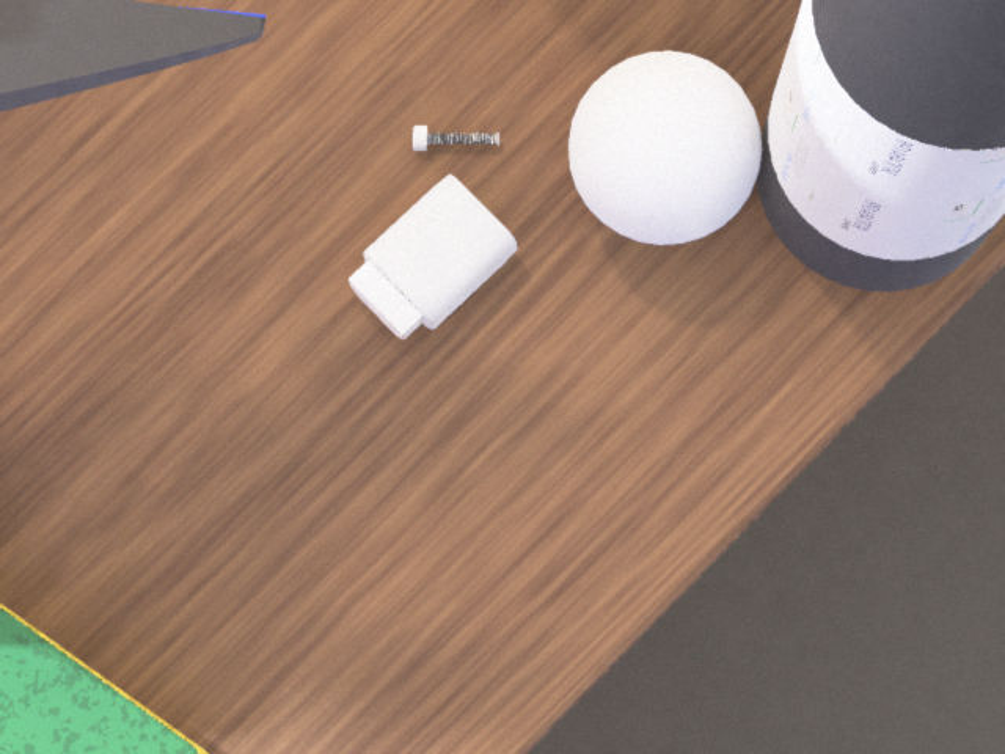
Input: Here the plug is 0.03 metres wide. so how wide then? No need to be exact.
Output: 0.03 metres
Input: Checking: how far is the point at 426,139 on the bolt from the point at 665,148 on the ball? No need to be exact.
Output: approximately 0.09 metres
